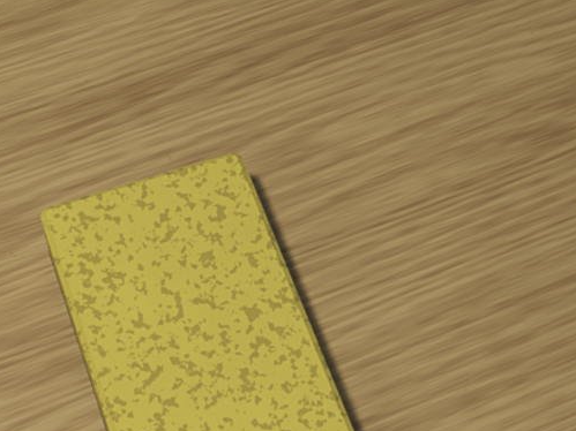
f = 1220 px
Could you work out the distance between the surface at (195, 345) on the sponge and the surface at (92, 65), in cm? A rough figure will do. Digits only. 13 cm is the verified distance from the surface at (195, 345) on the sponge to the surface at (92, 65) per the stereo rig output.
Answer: 13
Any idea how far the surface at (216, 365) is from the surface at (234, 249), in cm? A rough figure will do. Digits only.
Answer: 4
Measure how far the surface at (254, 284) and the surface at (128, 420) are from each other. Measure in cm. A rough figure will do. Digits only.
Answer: 6
